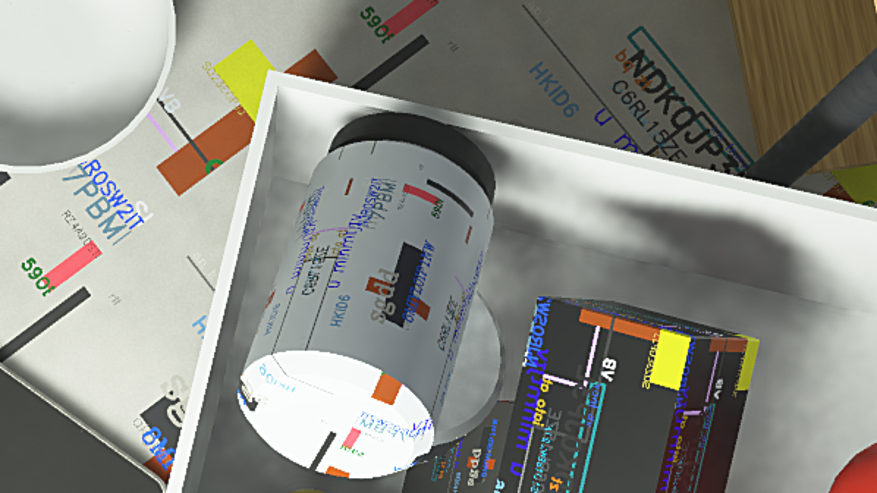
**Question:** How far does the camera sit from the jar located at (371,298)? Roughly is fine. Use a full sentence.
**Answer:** Along the camera's viewing axis, the jar located at (371,298) is 80 centimetres out.

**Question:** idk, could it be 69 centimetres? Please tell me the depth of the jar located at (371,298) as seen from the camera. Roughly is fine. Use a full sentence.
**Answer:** Seen from the camera, the jar located at (371,298) lies at a depth of 80 centimetres.

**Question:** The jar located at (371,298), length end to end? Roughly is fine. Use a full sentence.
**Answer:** The true length of the jar located at (371,298), not its pixel size, is 14 centimetres.

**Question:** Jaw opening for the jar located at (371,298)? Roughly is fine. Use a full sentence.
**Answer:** The true width of the jar located at (371,298) is 7 centimetres.

